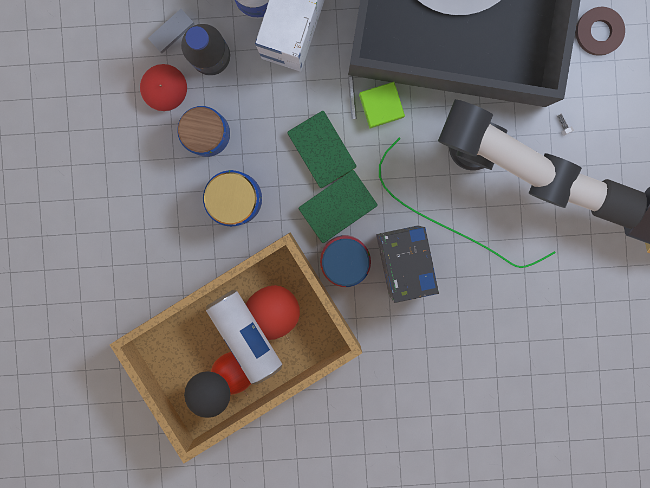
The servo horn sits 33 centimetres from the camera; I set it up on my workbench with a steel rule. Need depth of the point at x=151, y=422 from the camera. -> 218 centimetres
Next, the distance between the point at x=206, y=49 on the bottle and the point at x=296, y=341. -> 47 centimetres
